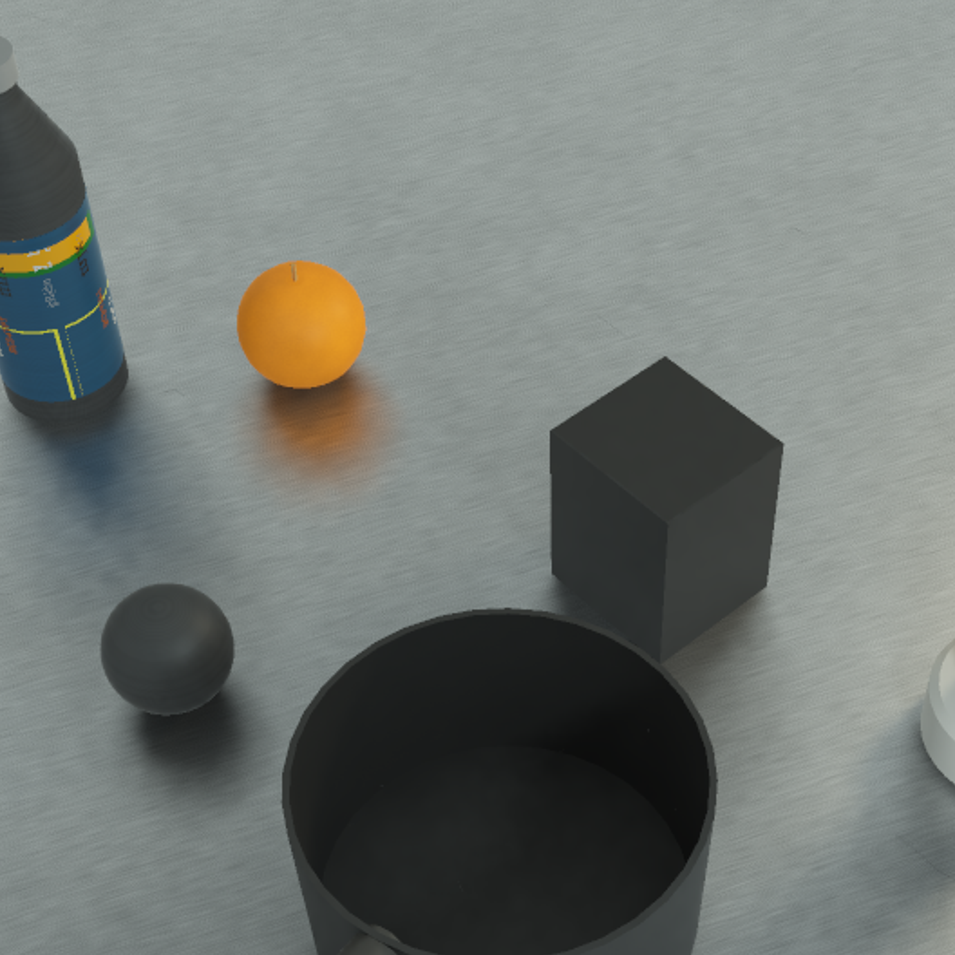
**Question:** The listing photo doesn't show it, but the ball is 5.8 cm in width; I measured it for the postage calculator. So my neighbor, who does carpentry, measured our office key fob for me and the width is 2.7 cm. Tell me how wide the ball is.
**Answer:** 5.8 cm

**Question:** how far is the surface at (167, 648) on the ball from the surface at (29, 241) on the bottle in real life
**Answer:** 21.9 cm

